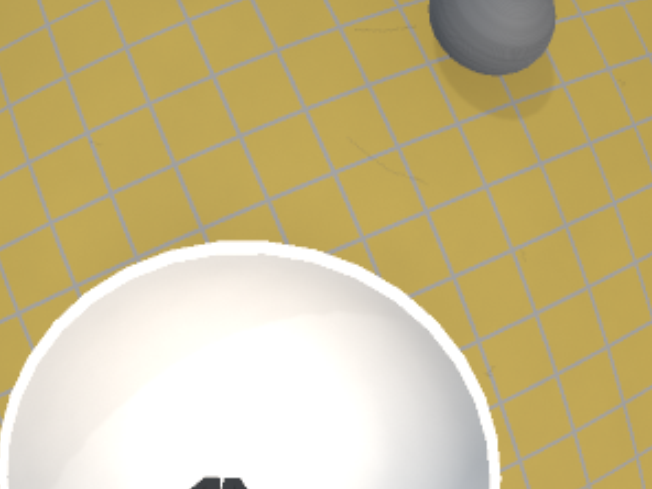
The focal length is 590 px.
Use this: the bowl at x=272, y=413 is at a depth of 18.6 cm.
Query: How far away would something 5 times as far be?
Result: 93 cm
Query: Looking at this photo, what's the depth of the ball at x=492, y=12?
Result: roughly 16.5 cm
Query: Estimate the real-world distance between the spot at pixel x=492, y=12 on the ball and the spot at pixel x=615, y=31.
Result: roughly 8.4 cm
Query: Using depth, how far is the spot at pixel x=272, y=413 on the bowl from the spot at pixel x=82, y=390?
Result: roughly 6.2 cm
